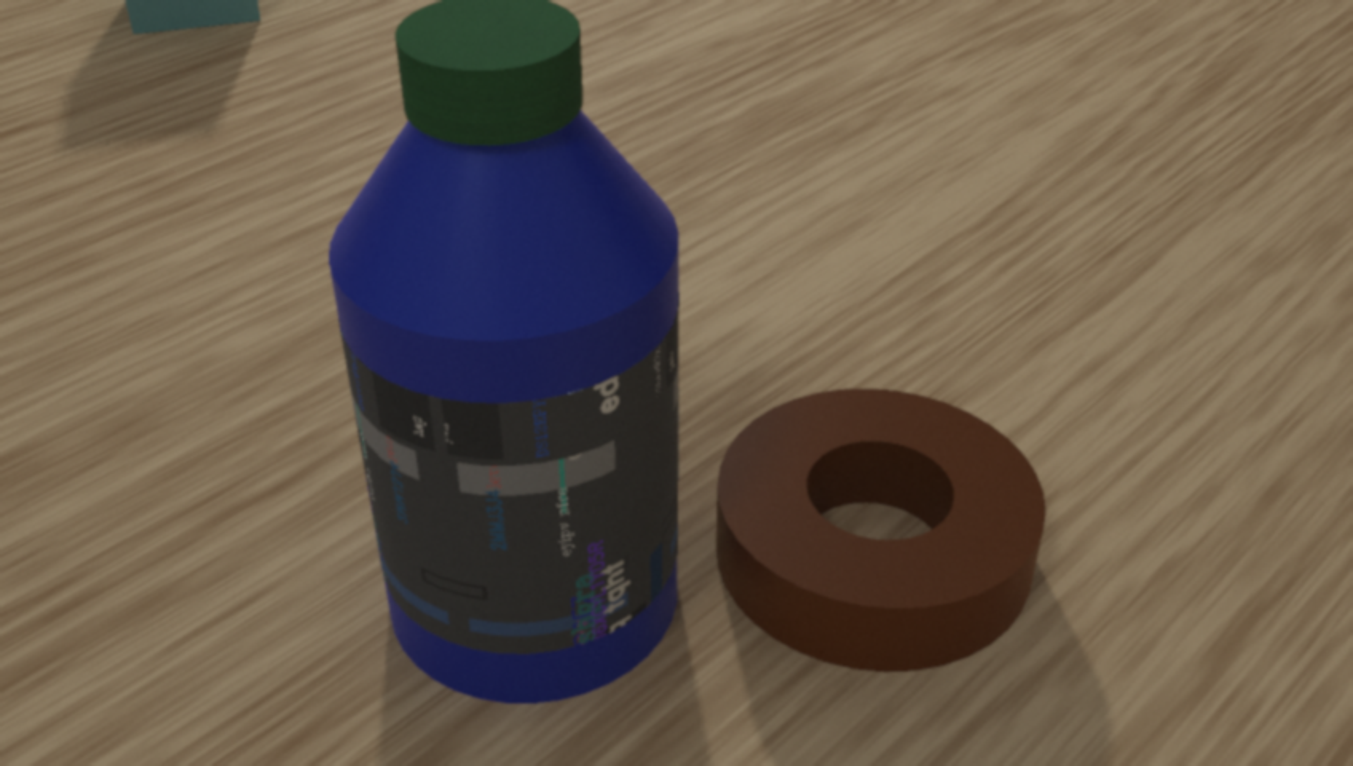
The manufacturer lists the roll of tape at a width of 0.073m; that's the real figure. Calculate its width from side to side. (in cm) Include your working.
Physical span = 7.3 cm, as given
No estimate is needed, so the answer is 7.3 cm.
